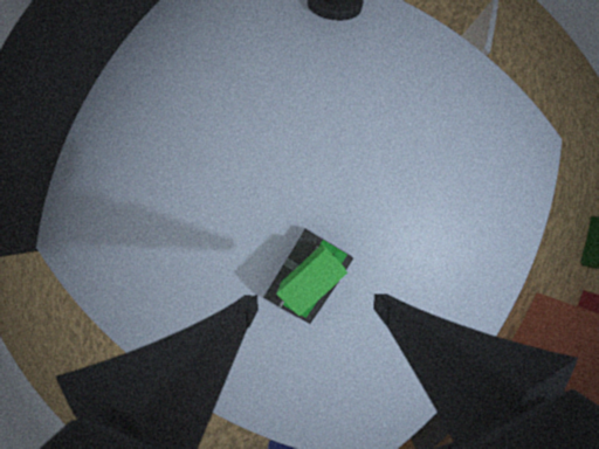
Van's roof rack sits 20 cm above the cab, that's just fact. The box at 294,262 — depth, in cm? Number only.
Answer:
26
